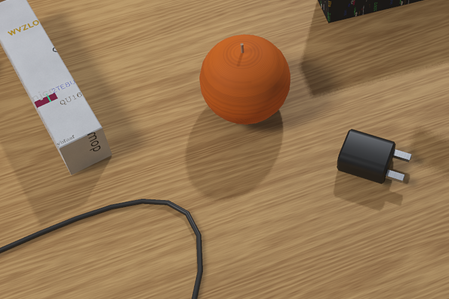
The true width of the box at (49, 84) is 38mm.
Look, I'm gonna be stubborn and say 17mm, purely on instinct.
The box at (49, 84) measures 38mm across.
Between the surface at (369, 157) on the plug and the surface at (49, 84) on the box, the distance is 286mm.
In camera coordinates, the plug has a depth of 642mm.
